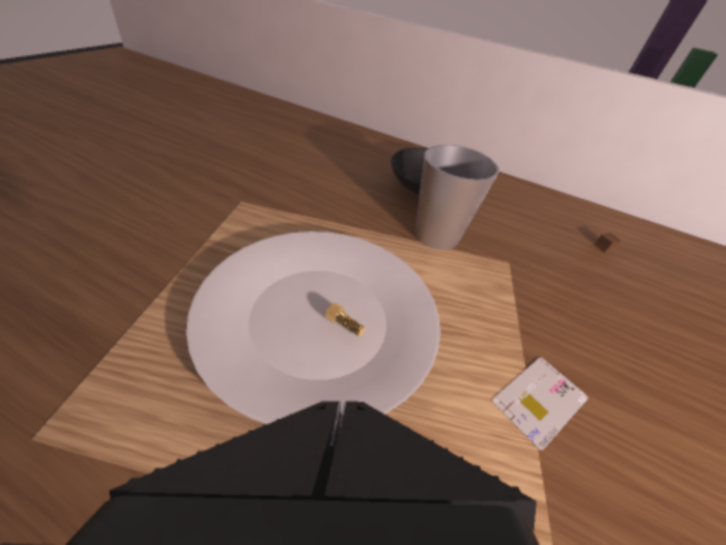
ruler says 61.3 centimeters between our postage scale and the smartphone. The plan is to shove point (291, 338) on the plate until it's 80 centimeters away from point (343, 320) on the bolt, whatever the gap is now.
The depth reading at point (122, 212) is 45.4 centimeters.
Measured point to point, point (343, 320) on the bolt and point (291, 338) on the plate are 5.4 centimeters apart.
